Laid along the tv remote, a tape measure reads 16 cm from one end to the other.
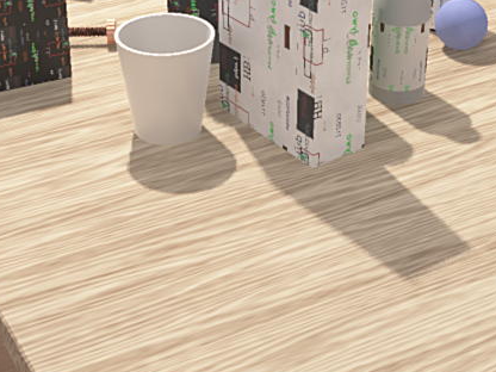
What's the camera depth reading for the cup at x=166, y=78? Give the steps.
Physical size ≈ 12.7 cm
Edge pixels: (164, 13), (164, 144)
Size in pixels = 144 − 13 = 131 px
Focal length ≈ 1150 px
Distance = focal length × physical size ÷ size in pixels = 1150 × 12.7 ÷ 131 = 111.5 cm
